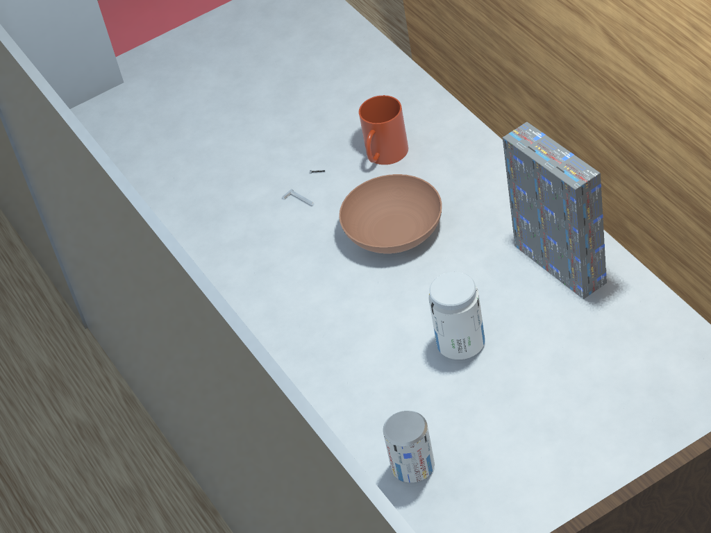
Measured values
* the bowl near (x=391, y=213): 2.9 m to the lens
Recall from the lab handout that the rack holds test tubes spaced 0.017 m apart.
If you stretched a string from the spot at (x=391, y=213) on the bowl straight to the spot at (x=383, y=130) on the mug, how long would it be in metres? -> 0.15
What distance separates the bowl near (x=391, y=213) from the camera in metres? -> 2.9
